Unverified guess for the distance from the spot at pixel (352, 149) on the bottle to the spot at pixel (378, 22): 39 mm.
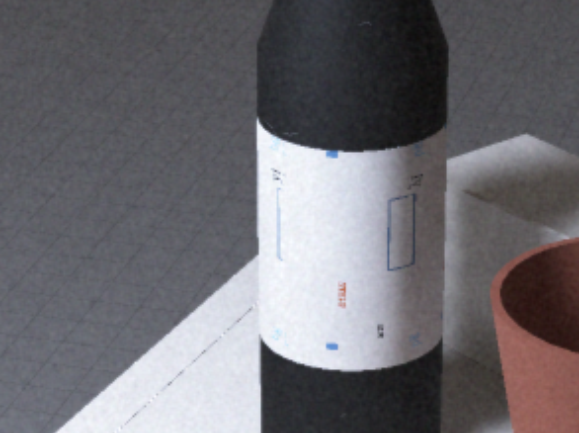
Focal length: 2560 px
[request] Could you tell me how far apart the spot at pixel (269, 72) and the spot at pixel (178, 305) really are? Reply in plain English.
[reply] The Euclidean distance from the spot at pixel (269, 72) to the spot at pixel (178, 305) measures 835 mm.
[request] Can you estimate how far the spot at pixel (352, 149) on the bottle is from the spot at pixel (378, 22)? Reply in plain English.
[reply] Between the spot at pixel (352, 149) on the bottle and the spot at pixel (378, 22), the distance is 40 mm.
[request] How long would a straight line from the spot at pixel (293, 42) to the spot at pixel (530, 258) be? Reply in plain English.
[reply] A string stretched from the spot at pixel (293, 42) to the spot at pixel (530, 258) would measure 101 mm.
